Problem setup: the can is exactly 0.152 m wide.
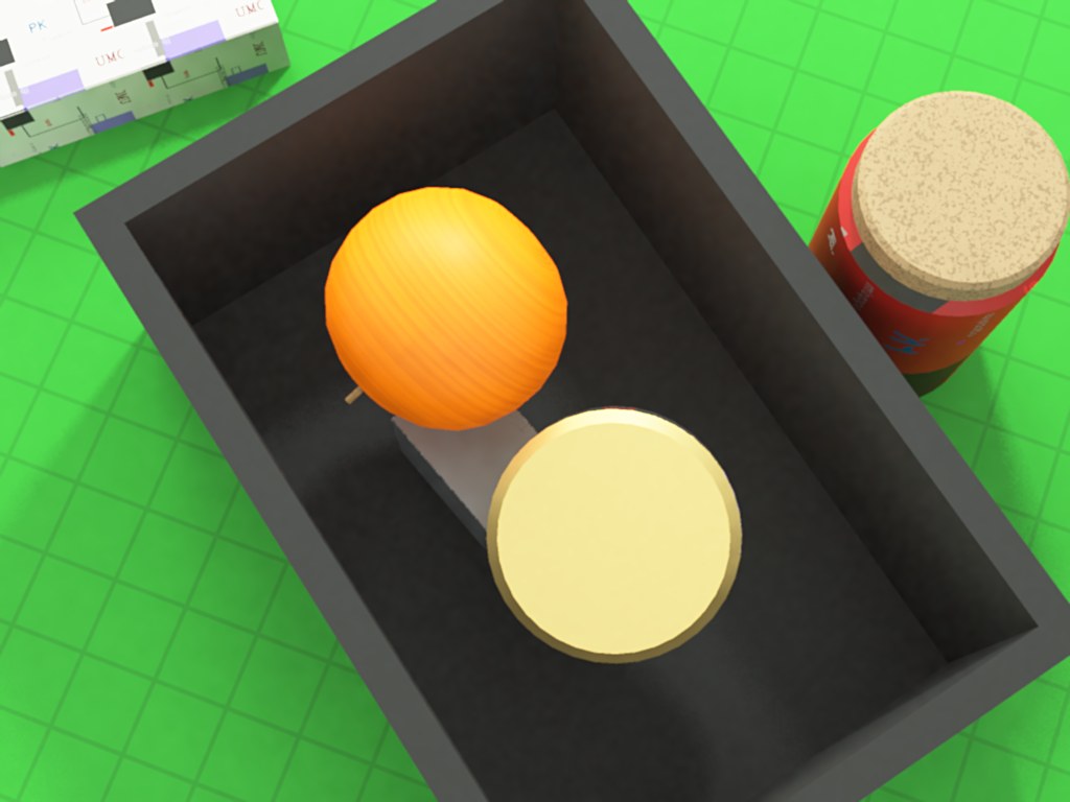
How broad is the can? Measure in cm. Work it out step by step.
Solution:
Actual size ≈ 15.2 cm (given)
There's nothing to calculate: the width is 15.2 cm.
